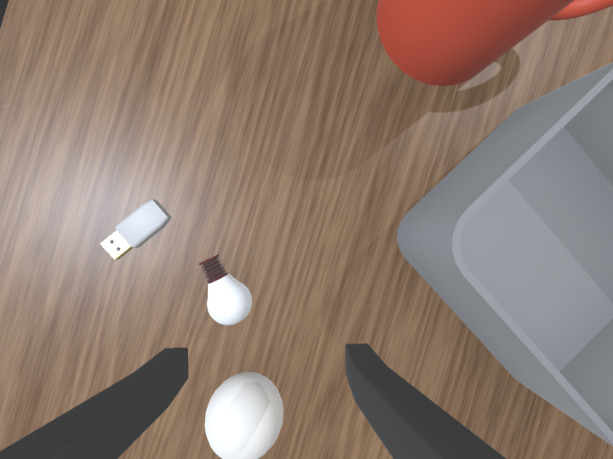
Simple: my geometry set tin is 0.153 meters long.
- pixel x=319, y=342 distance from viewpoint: 0.17 meters
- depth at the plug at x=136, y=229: 0.153 meters
